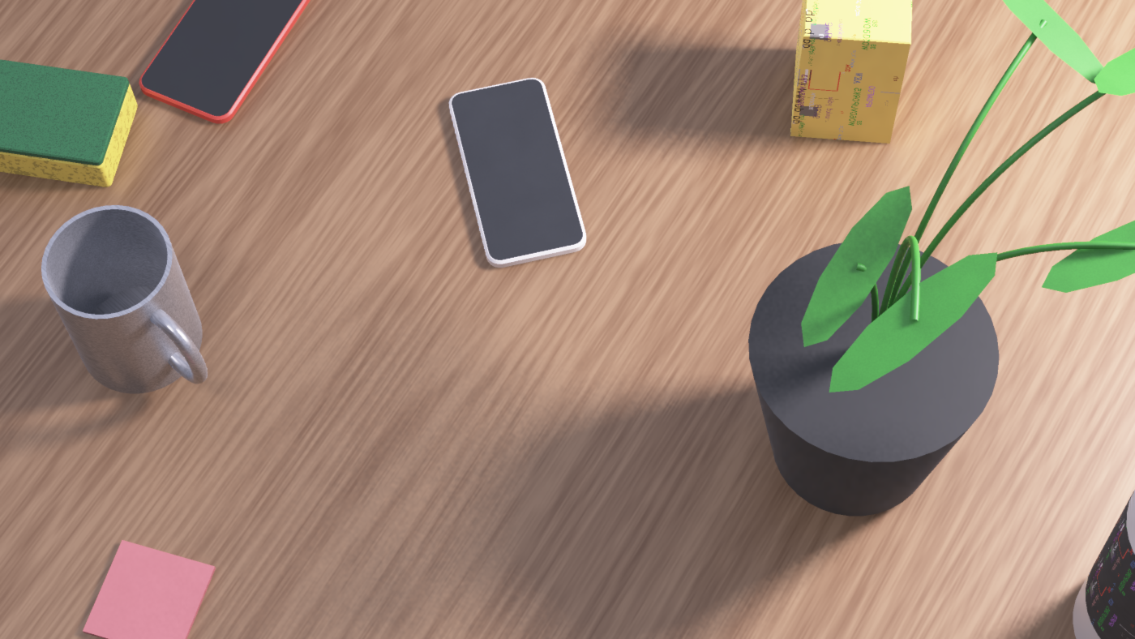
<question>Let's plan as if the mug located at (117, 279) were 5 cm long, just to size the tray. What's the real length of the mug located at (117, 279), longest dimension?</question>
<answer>13 cm.</answer>
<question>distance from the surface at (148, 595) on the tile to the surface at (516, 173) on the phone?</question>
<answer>38 cm.</answer>
